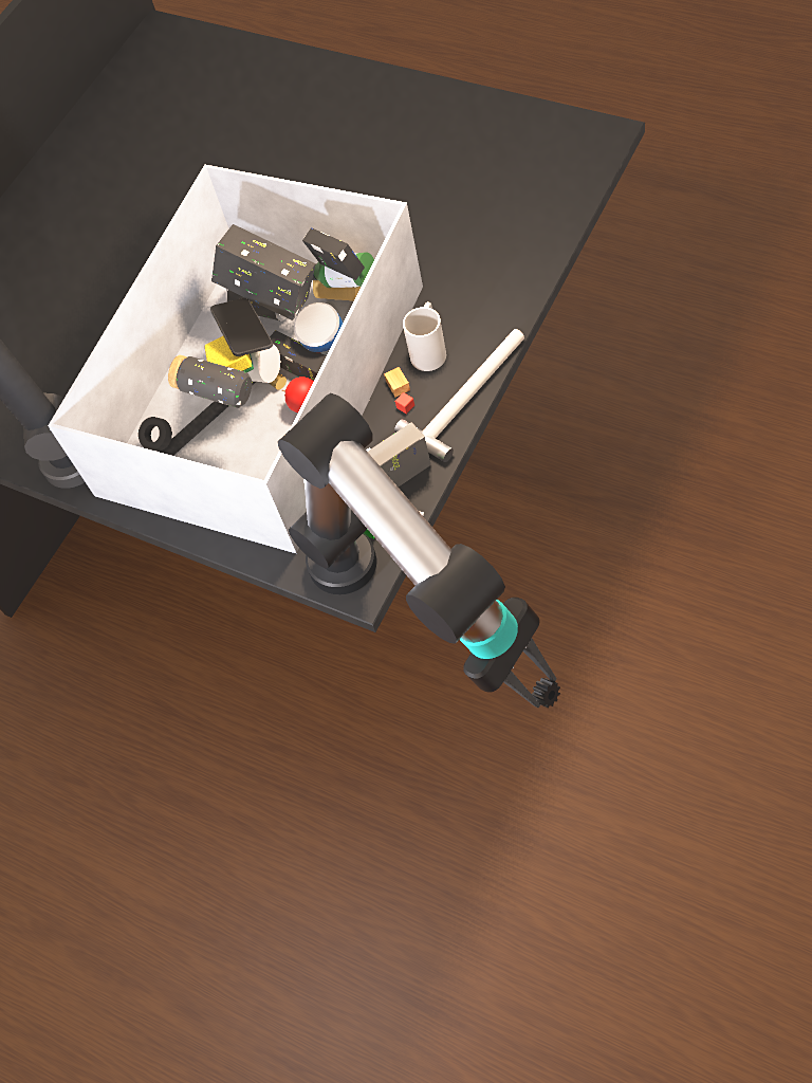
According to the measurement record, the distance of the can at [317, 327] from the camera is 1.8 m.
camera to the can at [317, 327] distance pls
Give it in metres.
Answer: 1.8
